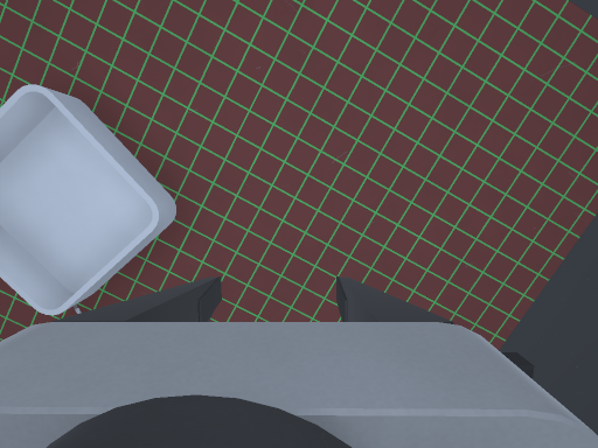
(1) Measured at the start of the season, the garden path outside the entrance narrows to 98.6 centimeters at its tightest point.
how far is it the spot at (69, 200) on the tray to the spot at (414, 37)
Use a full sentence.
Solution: The straight-line distance between the spot at (69, 200) on the tray and the spot at (414, 37) is 40.3 centimeters.
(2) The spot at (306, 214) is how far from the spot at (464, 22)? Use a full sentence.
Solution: Between the spot at (464, 22) and the spot at (306, 214), the distance is 25.1 centimeters.
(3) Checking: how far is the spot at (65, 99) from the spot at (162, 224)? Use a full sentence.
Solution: The vector from the spot at (65, 99) to the spot at (162, 224) has a length of 14.7 centimeters.
